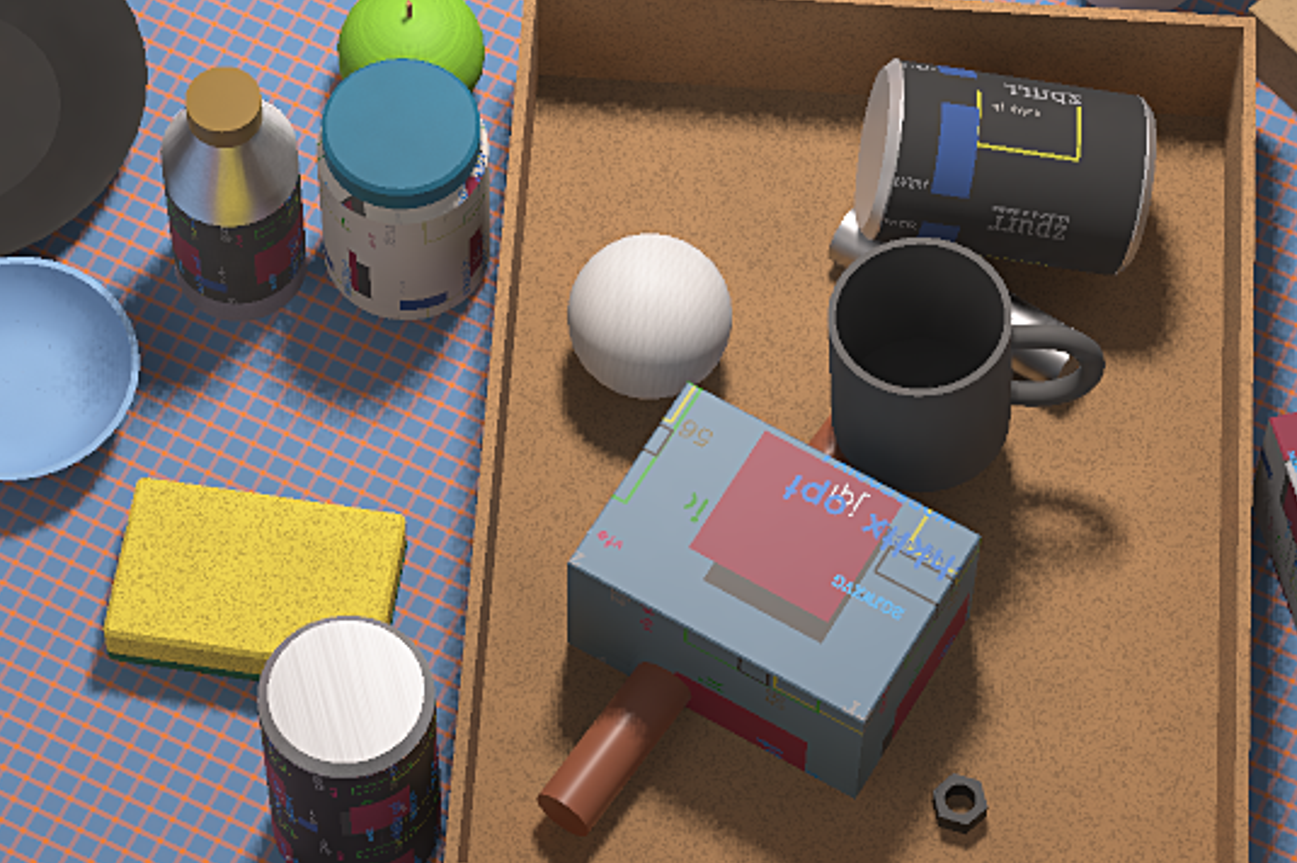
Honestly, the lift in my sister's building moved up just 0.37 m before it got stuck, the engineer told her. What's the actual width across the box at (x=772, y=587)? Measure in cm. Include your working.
Distance from the camera: about 207.1 cm
Edge pixels: (610, 500), (931, 675)
Size in the image = sqrt((931 - 610)^2 + (675 - 500)^2) = 366 px
Focal length: about 5330 px
Actual size = distance from the camera * size in the image / focal length = 207.1 * 366 / 5330 = 14.2 cm
